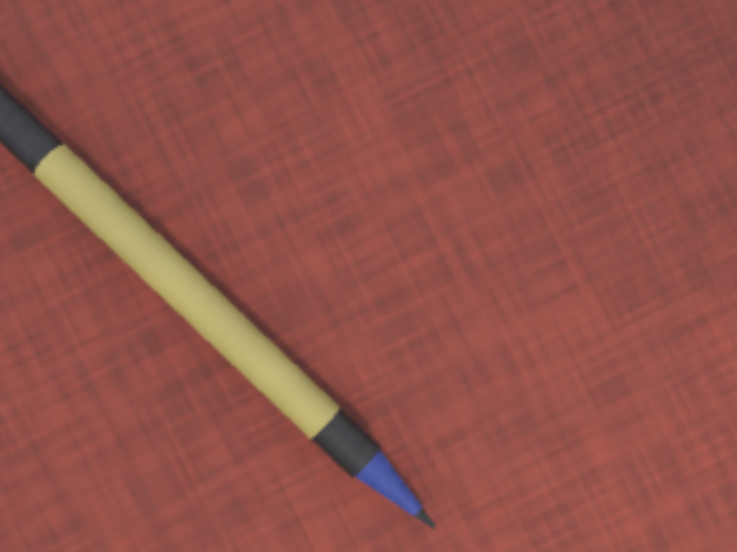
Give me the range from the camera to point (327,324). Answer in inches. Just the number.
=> 8.6
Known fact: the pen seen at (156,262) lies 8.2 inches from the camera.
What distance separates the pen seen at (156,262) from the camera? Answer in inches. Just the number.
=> 8.2
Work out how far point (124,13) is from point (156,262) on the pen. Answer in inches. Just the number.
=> 2
